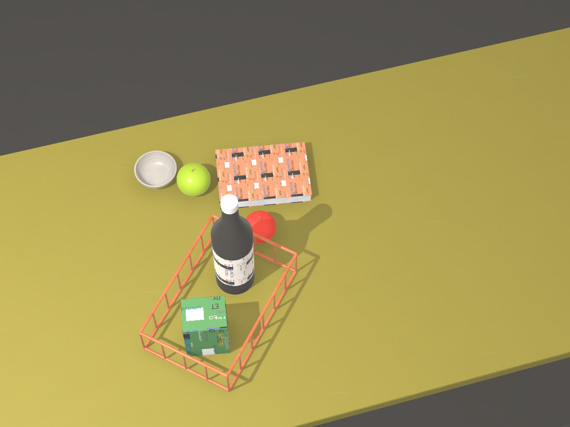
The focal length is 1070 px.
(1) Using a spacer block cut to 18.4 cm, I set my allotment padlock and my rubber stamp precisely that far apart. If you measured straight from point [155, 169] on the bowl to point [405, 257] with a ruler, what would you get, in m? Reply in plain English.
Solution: It comes to 0.54 metres.
